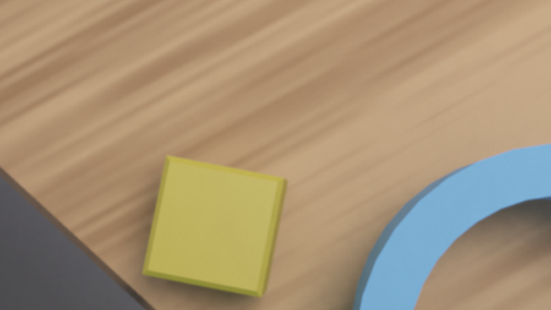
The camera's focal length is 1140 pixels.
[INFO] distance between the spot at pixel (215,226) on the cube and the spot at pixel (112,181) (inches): 2
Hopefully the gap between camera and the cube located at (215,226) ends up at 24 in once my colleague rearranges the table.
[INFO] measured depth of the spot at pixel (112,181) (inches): 13
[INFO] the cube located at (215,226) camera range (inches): 12
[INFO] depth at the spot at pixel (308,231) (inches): 13
